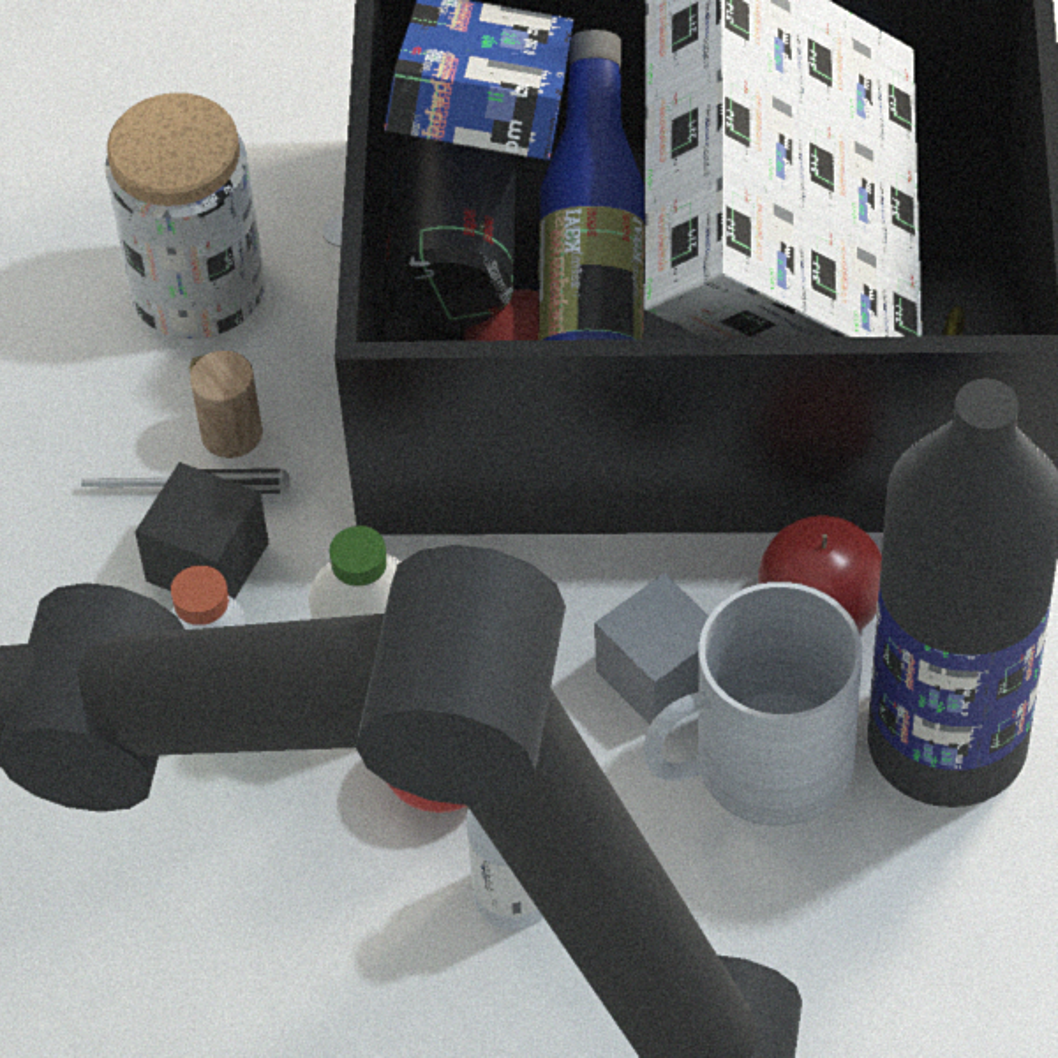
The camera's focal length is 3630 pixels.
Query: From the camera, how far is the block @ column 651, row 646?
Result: 1.98 metres.
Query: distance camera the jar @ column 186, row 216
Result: 2.09 metres.
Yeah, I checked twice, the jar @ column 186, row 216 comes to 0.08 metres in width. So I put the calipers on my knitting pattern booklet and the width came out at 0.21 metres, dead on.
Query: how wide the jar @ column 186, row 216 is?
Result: 0.08 metres.
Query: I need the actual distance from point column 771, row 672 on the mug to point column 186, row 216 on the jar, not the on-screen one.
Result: 0.42 metres.
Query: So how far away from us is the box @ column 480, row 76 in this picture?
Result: 1.95 metres.
